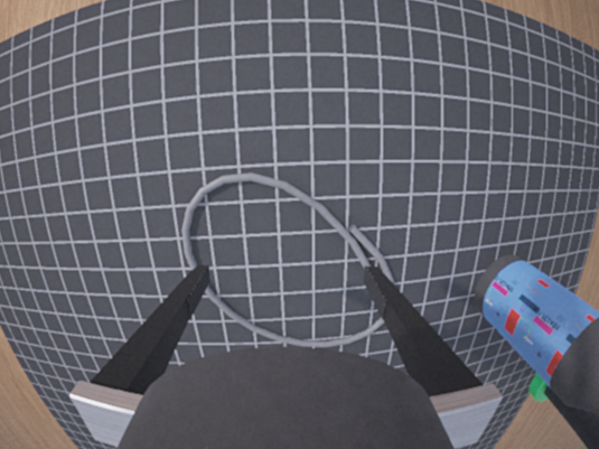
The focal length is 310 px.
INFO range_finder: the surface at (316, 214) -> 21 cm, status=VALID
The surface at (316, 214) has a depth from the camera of 21 cm.
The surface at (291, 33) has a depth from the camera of 17 cm.
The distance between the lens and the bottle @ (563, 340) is 14.1 cm.
